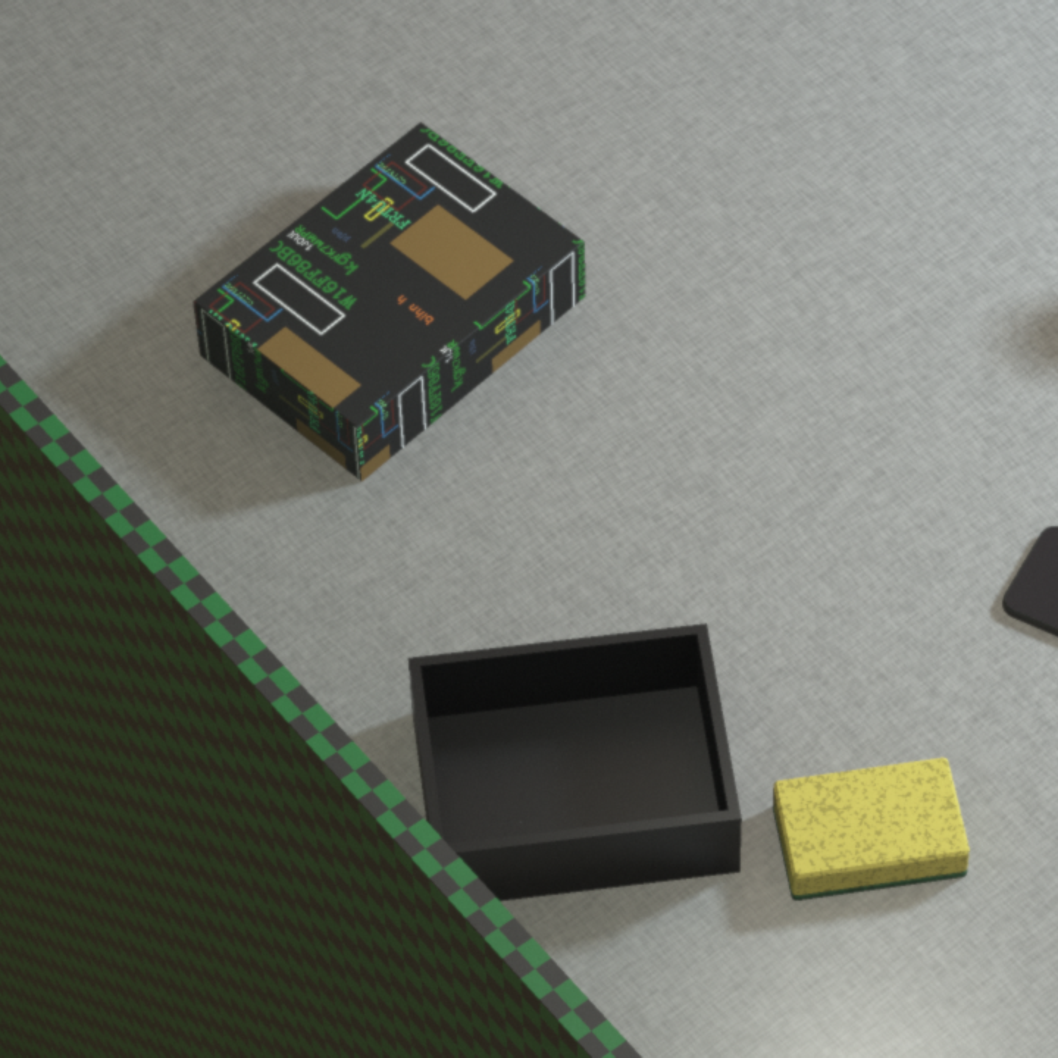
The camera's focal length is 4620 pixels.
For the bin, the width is 0.19 metres.
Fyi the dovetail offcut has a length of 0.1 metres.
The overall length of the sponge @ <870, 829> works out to 0.11 metres.
